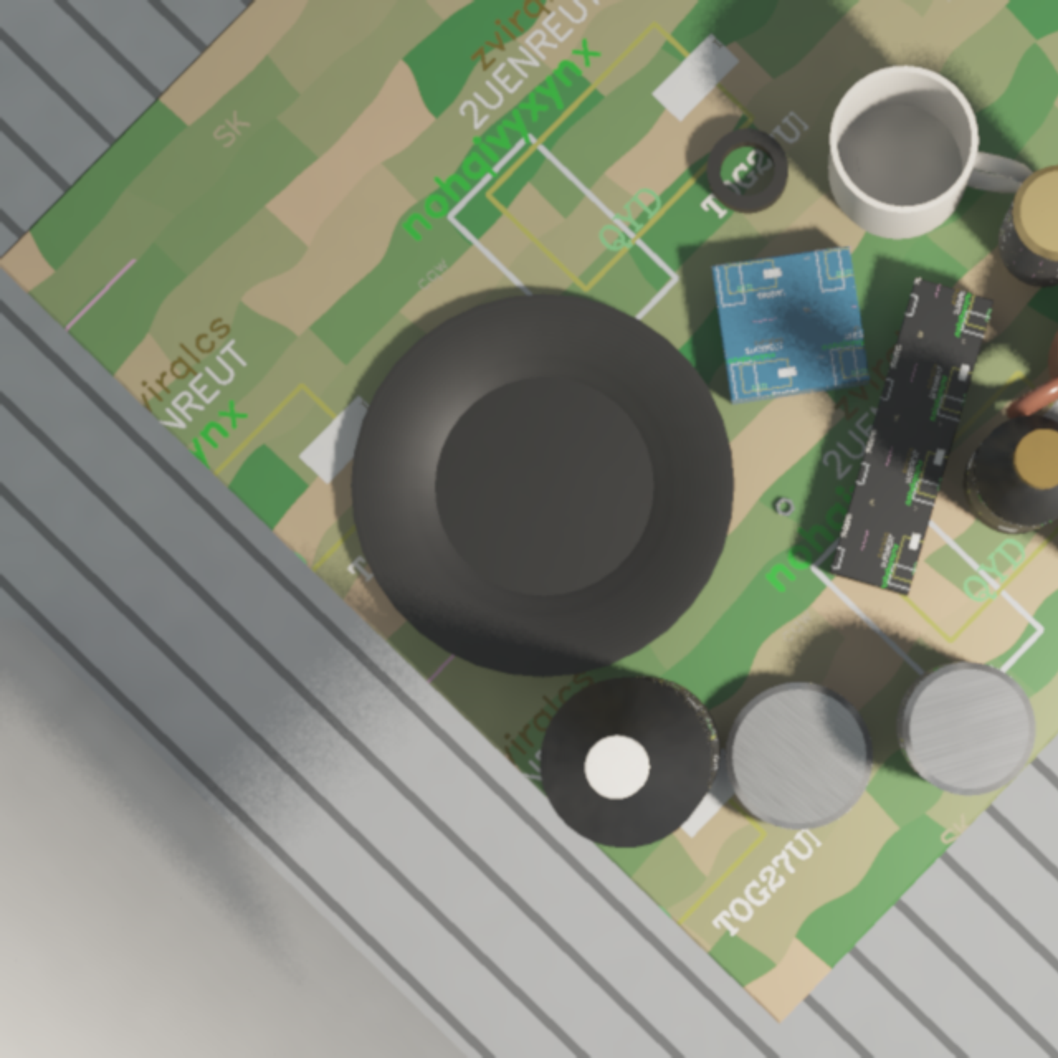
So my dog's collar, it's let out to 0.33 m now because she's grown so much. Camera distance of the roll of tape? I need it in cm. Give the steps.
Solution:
Real size ≈ 4.6 cm
Opposite edges: (708, 171), (787, 171)
Apparent size = 787 - 708 = 79 px
Focal length ≈ 3210 px
Distance = focal length · real size / apparent size = 3210 · 4.6 / 79 = 186.9 cm
